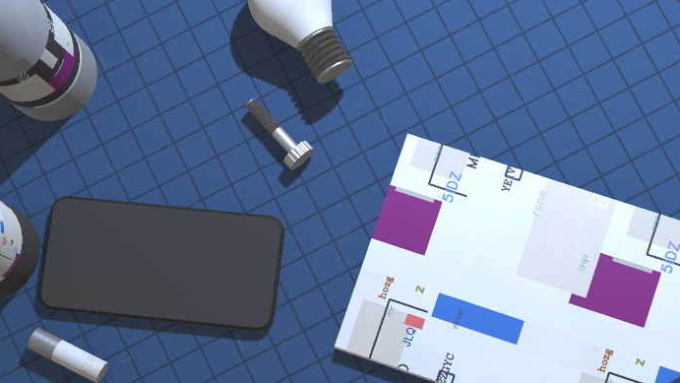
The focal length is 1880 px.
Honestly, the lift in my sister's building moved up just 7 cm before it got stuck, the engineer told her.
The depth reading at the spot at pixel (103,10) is 122 cm.
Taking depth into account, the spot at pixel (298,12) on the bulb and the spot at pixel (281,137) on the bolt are 8 cm apart.
